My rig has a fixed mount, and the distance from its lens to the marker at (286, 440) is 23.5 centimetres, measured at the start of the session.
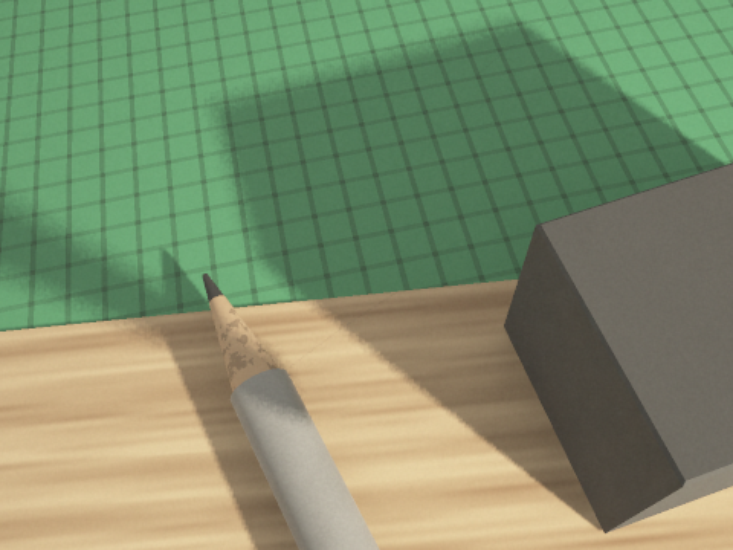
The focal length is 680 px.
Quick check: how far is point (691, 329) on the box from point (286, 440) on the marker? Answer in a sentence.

I get 13.3 centimetres.

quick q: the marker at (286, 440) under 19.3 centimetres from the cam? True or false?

false

